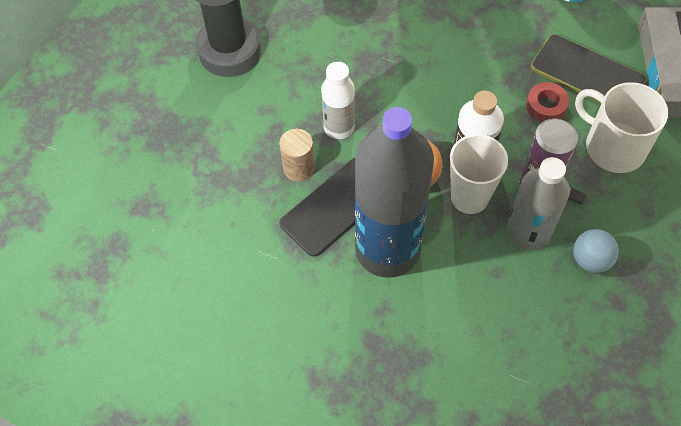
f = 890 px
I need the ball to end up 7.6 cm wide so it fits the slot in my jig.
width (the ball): 5.5 cm
